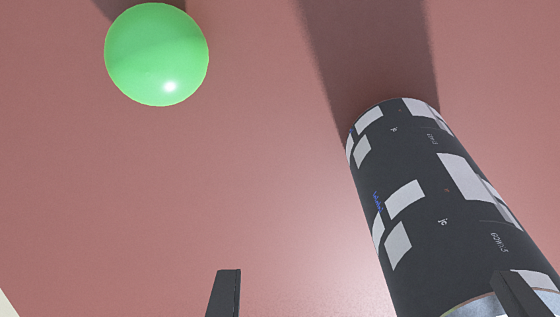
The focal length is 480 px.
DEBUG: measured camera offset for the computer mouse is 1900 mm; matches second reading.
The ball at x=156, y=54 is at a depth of 181 mm.
